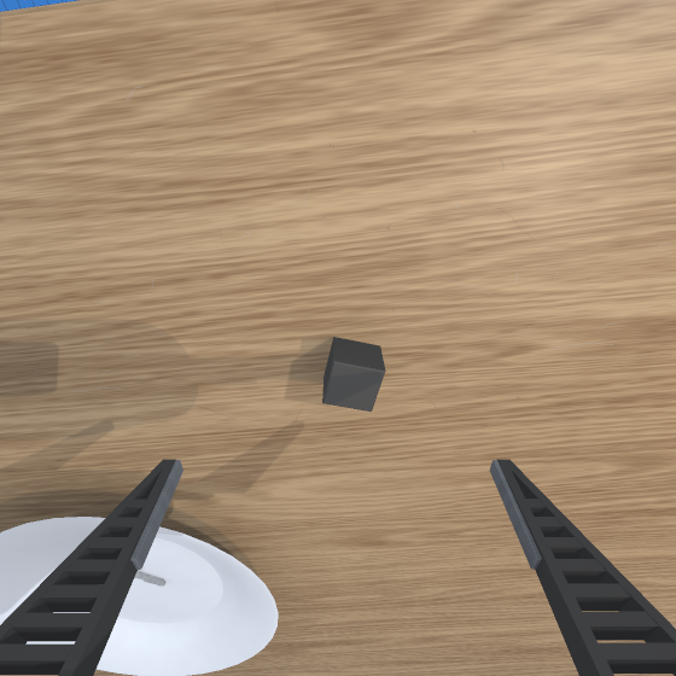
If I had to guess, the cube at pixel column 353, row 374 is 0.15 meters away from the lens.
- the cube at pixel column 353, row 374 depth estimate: 0.17 meters
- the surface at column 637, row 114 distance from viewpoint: 0.14 meters
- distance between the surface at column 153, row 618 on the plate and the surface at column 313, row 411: 0.26 meters
